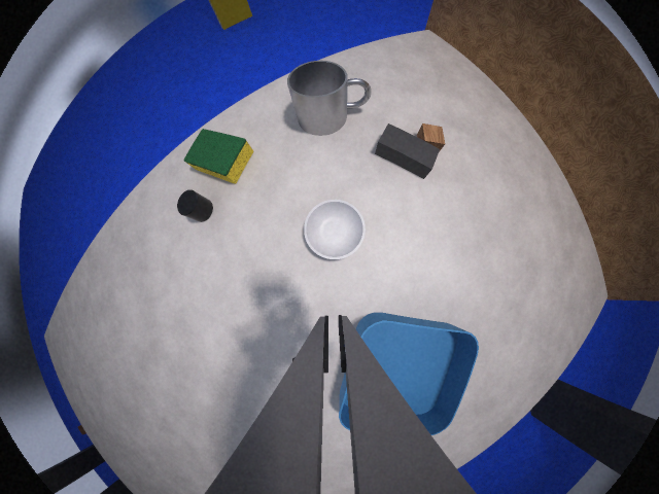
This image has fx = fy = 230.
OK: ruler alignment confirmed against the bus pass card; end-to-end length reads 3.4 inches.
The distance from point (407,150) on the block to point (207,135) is 12.1 inches.
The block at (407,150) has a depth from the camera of 11.3 inches.
